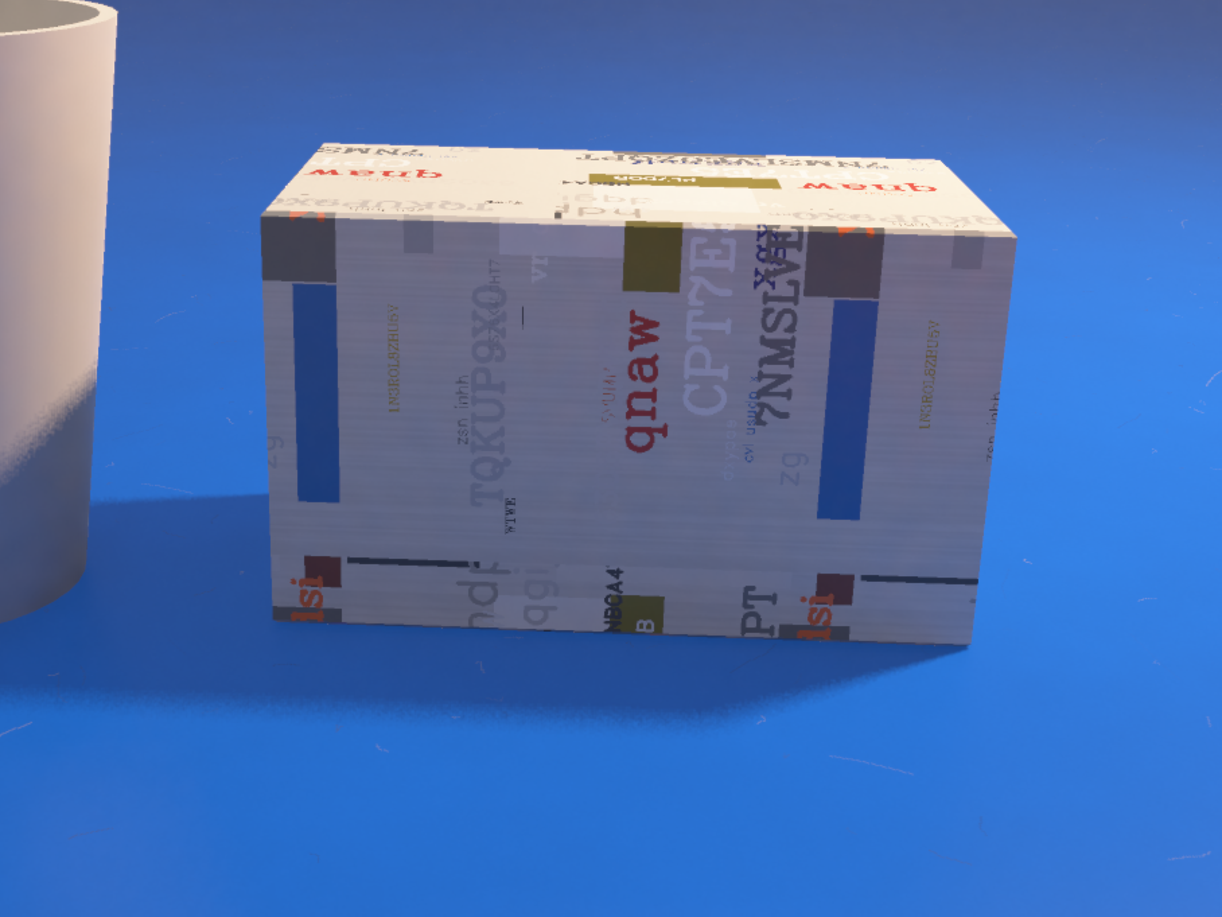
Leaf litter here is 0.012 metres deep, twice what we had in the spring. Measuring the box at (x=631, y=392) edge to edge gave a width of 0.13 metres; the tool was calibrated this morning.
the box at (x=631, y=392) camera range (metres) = 0.303
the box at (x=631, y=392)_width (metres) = 0.13
